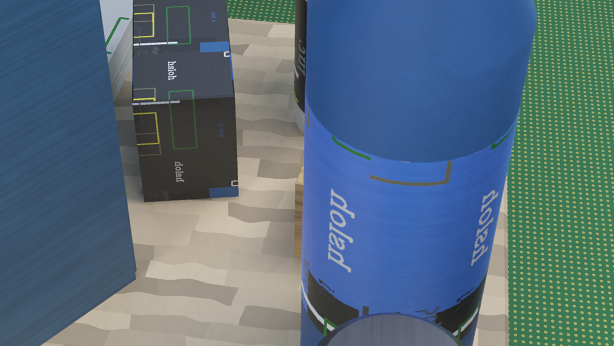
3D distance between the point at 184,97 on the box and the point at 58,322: 12 centimeters
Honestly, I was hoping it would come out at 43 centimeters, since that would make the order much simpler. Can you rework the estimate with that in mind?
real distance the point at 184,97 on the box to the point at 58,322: 12 centimeters
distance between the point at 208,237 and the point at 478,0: 25 centimeters
